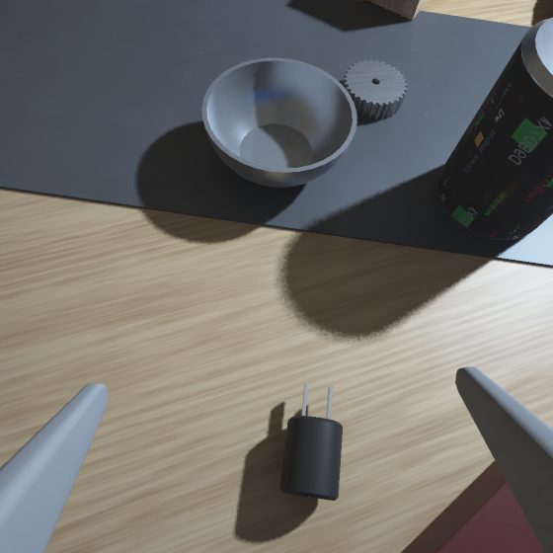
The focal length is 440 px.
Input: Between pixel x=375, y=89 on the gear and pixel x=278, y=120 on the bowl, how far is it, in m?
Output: 0.077m
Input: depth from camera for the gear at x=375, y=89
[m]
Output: 0.324m
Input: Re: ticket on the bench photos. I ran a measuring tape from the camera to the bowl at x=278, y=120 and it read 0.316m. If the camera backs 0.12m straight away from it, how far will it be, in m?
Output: 0.436m
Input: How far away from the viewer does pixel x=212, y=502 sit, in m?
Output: 0.214m
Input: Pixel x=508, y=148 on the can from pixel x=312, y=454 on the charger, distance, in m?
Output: 0.186m
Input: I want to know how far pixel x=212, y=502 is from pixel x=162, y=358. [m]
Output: 0.078m
